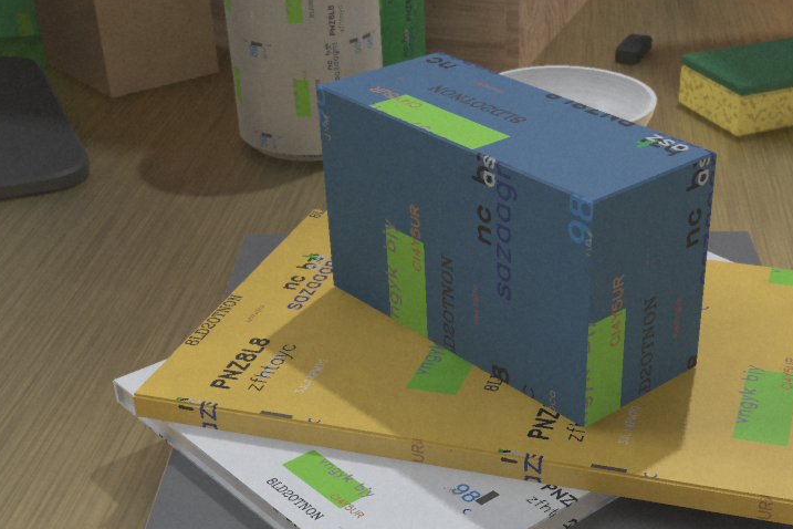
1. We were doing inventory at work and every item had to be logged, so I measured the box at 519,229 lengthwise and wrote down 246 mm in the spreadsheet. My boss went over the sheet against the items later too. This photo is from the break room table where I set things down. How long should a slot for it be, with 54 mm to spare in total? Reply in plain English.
It works out to 300 mm.
